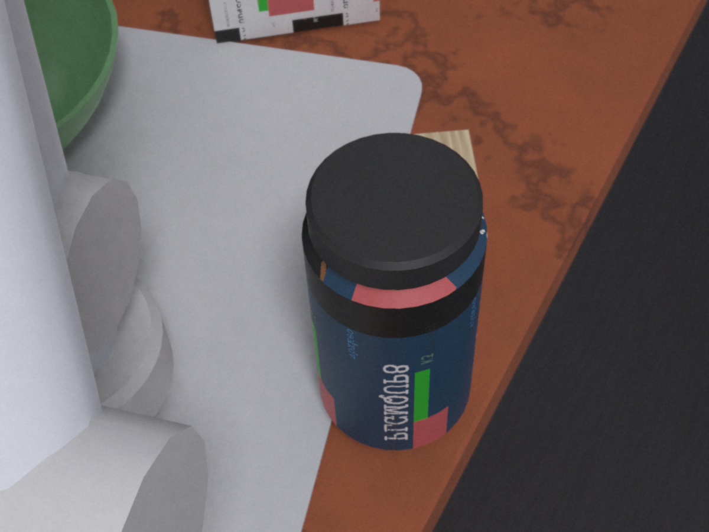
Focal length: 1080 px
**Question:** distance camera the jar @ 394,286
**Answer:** Depth: 354 millimeters.

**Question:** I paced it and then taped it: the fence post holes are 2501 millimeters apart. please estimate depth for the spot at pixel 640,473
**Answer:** About 1300 millimeters.

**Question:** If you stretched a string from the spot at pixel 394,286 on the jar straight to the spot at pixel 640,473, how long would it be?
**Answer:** Just about 1032 millimeters.

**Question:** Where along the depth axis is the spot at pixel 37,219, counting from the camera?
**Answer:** Around 232 millimeters.

